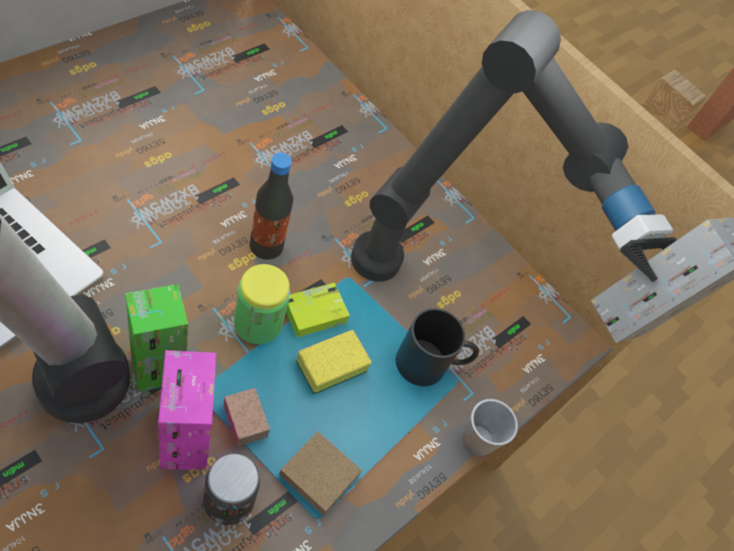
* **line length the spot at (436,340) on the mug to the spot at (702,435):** 129 centimetres.
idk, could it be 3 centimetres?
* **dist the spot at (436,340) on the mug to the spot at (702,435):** 129 centimetres.
